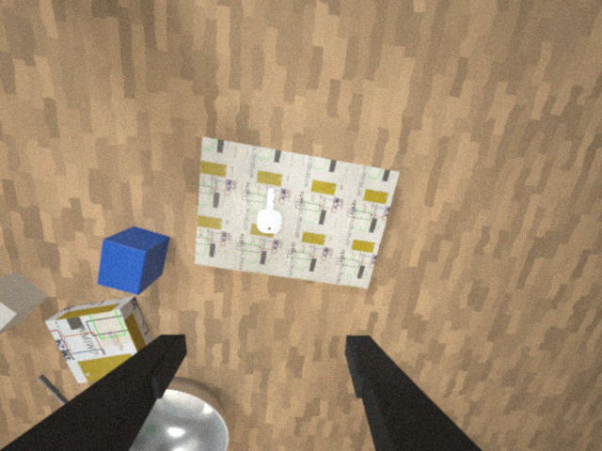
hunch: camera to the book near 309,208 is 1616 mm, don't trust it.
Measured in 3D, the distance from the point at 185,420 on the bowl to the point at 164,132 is 410 mm.
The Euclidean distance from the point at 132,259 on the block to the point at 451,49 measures 387 mm.
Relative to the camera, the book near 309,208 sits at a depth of 263 mm.
